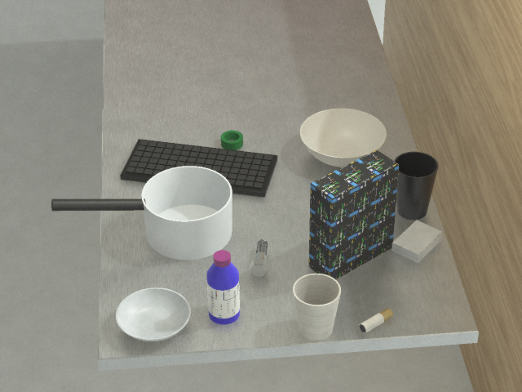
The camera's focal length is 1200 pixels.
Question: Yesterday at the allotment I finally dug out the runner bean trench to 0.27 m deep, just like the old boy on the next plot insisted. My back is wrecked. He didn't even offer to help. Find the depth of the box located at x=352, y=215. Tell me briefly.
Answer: The box located at x=352, y=215 sits about 2.13 m away.

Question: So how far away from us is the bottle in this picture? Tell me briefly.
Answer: The camera is 2.06 m from the bottle.

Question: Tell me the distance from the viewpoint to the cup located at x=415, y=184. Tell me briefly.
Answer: It's roughly 2.26 m from the lens.

